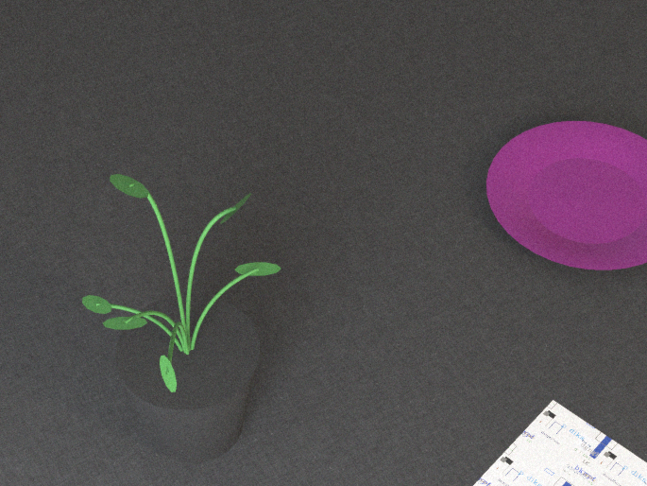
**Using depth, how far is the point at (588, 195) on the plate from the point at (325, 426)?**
1.6 ft

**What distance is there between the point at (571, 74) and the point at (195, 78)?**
1.7 ft

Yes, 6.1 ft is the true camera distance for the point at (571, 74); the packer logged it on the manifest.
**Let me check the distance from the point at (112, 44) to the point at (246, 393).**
2.3 ft

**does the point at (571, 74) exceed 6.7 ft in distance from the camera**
no

